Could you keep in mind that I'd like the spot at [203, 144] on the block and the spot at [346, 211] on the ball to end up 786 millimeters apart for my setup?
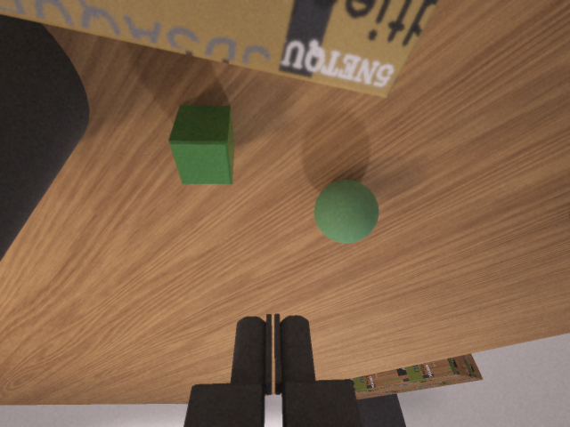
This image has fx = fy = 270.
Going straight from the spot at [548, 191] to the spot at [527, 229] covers 57 millimeters.
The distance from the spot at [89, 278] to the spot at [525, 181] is 368 millimeters.
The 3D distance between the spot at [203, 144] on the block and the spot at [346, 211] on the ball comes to 83 millimeters.
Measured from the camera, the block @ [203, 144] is 112 millimeters away.
